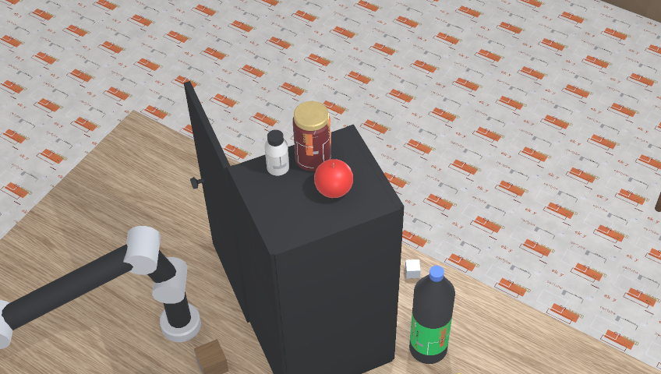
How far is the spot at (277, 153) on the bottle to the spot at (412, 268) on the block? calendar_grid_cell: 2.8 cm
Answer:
Straight line: 68 cm.
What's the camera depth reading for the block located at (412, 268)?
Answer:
247 cm or so.
